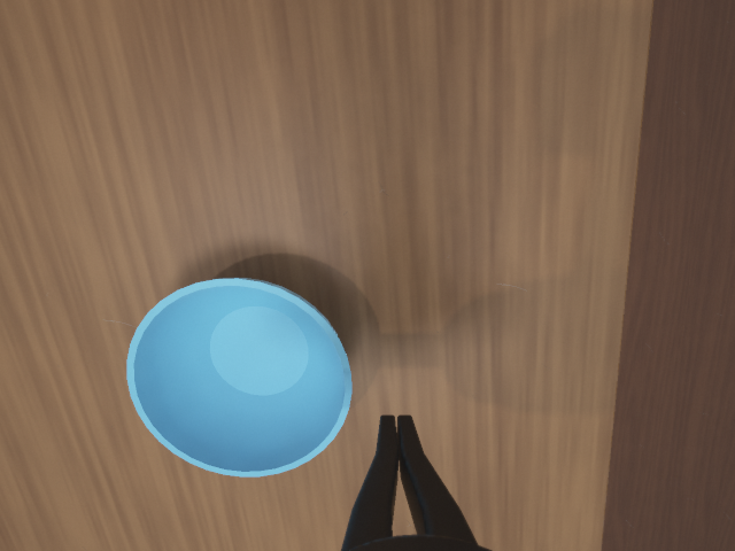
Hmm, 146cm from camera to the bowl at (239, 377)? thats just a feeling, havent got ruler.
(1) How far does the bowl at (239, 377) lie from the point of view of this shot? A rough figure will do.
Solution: About 19cm
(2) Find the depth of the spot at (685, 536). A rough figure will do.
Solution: About 116cm
